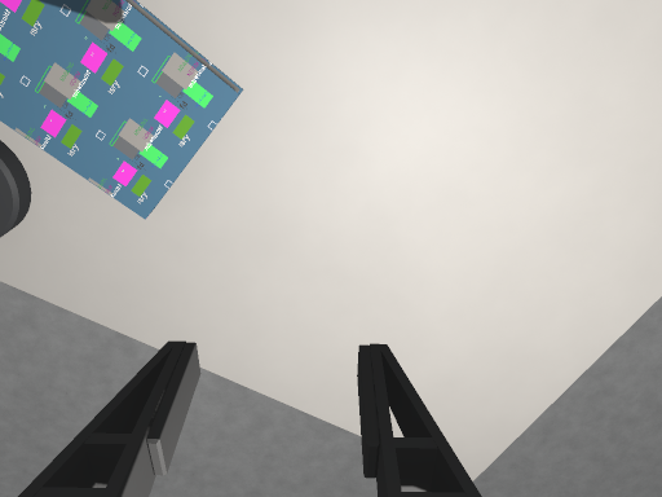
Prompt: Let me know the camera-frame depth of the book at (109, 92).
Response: ~12.8 inches

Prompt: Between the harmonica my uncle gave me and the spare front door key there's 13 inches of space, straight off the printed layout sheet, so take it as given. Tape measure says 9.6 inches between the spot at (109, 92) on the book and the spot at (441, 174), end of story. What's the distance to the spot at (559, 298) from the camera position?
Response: ~17.1 inches

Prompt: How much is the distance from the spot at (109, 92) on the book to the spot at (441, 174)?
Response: 9.6 inches

